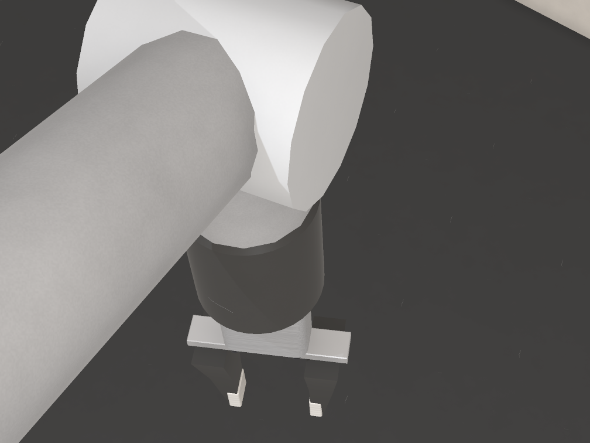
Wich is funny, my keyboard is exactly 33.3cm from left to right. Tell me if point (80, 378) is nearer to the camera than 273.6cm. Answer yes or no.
Yes.
